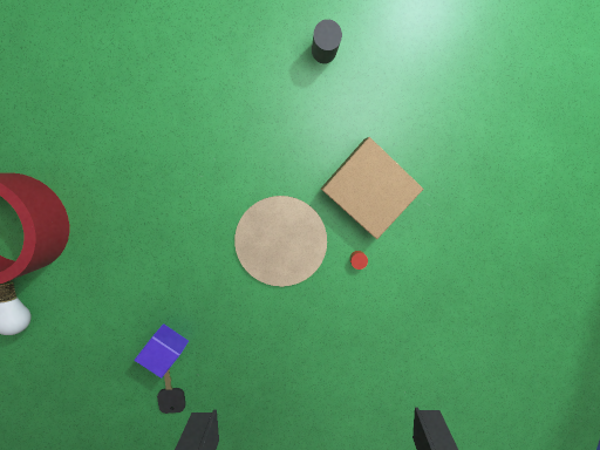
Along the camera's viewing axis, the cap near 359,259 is 14.5 inches out.
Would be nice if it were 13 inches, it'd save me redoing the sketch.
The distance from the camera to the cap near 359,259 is 14.5 inches.
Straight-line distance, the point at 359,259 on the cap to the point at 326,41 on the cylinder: 7.7 inches.
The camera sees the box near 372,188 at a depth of 13.5 inches.
